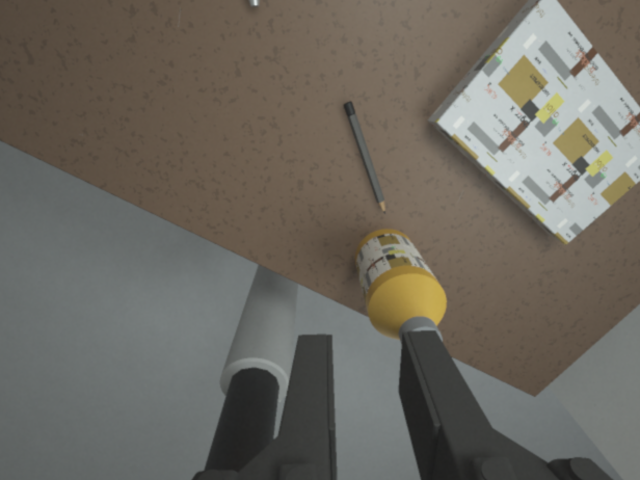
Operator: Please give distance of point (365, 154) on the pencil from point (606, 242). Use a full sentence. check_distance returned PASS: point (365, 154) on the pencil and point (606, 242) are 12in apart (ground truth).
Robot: Point (365, 154) on the pencil and point (606, 242) are 12in apart.
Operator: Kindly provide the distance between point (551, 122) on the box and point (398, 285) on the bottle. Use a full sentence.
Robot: Point (551, 122) on the box and point (398, 285) on the bottle are 8.1in apart.
